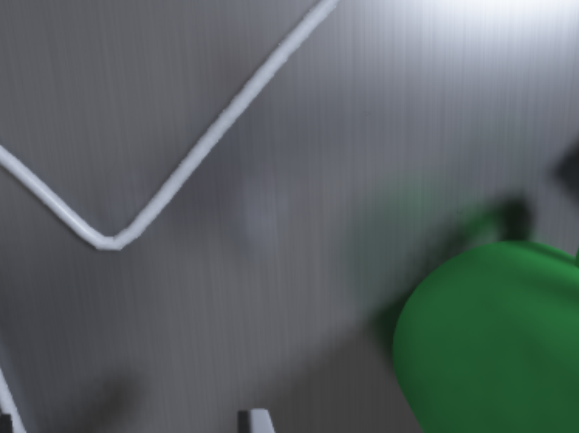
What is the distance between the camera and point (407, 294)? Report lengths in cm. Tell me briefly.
18.8 cm from the camera.
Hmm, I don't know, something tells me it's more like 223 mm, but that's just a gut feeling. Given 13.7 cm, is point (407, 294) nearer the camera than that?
no
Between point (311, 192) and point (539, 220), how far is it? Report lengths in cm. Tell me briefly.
Close to 7.5 cm.
